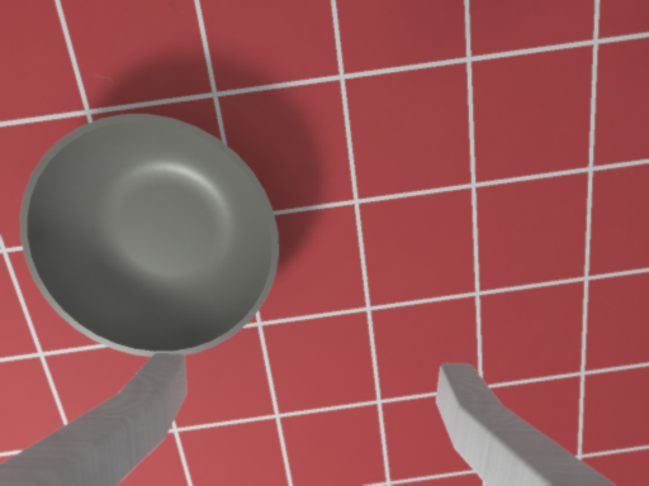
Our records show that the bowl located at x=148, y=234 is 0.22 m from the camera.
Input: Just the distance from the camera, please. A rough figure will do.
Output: Measured from the camera, the bowl located at x=148, y=234 is 0.22 m away.
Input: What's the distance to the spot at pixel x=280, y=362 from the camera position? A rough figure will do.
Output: The distance from the camera to the spot at pixel x=280, y=362 is 0.25 m.
